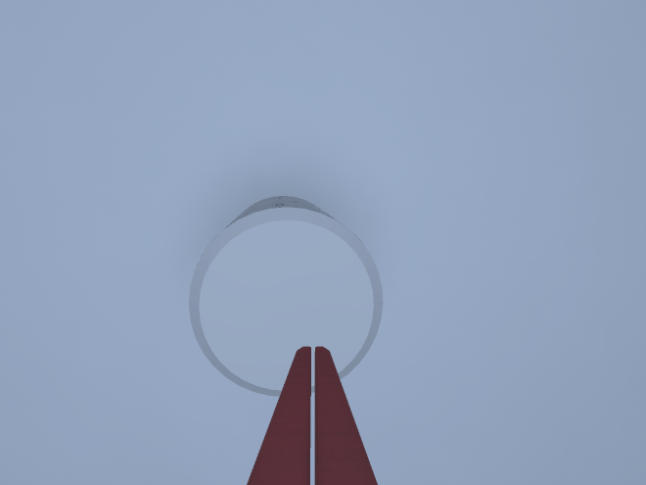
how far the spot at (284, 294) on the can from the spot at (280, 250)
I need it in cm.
About 1.5 cm
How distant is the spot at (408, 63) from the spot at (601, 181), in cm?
About 13.5 cm
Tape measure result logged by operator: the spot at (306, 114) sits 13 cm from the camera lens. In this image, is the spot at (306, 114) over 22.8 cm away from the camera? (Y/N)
N
